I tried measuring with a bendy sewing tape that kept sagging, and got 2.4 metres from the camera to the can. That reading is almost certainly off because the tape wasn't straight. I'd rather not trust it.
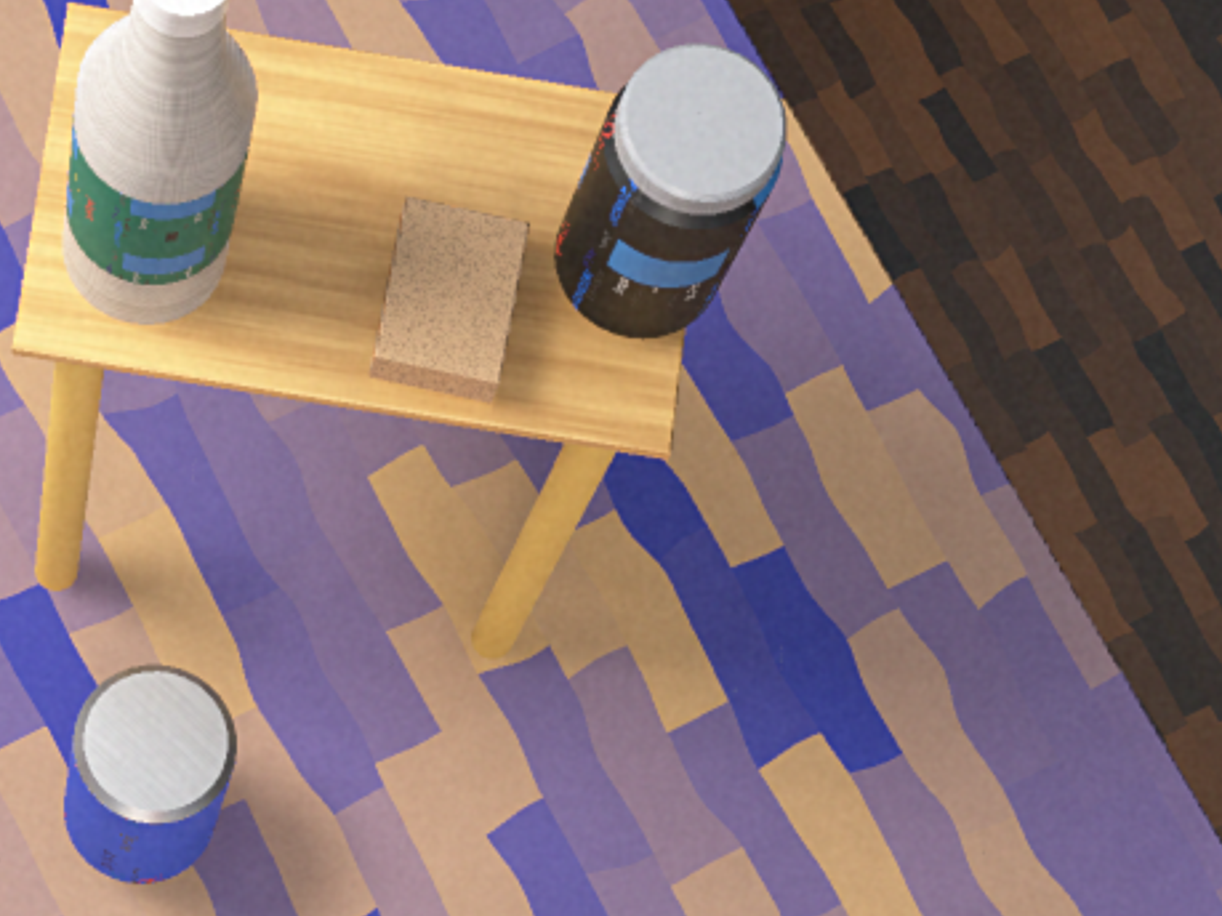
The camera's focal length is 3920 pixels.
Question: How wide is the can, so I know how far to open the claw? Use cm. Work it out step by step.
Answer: Distance from the camera ≈ 157.2 cm
Edge pixels: (73, 751), (221, 796)
Size in the image = √((221 - 73)² + (796 - 751)²) = 155 px
Real size = distance from the camera · size in the image / focal length = 157.2 · 155 / 3920 = 6.2 cm
